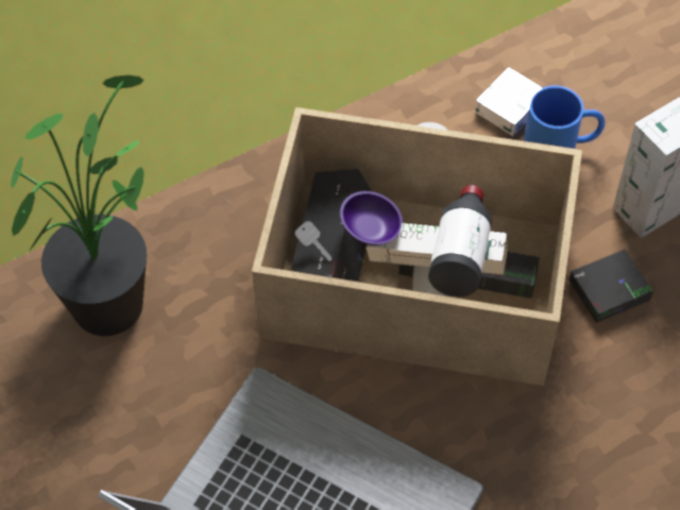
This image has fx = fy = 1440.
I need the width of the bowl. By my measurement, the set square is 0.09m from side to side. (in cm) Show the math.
Depth: about 187.4 cm
Edges: (342, 204), (398, 232)
Size in the image = sqrt((398 - 342)^2 + (232 - 204)^2) = 63 px
Actual size = depth * size in the image / focal length = 187.4 * 63 / 1440 = 8.2 cm
